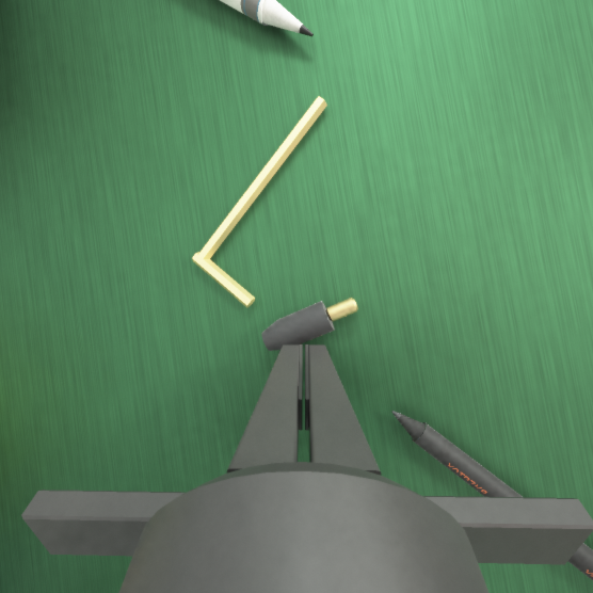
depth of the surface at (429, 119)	12 centimetres.
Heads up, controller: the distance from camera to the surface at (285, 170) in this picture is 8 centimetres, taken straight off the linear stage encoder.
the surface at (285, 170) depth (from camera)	8 centimetres.
